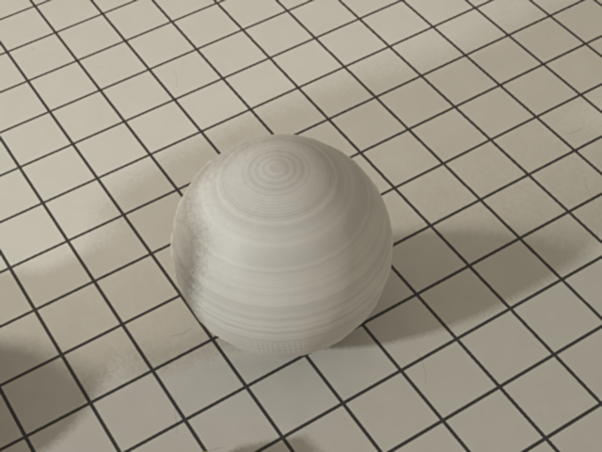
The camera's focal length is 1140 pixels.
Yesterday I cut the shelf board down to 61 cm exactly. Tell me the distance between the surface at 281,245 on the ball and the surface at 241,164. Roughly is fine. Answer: about 3 cm
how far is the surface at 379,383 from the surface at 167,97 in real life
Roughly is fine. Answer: about 15 cm
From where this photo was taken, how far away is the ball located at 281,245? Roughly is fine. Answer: about 31 cm
